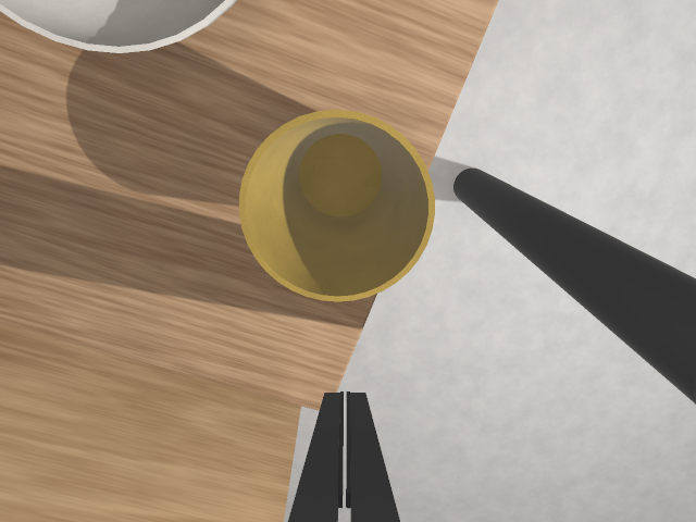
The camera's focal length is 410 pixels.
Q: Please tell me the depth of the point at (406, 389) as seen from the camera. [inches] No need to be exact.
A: 51
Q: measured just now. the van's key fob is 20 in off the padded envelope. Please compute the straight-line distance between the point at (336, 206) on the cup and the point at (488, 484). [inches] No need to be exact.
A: 59
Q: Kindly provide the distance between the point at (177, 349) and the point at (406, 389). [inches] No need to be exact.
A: 42
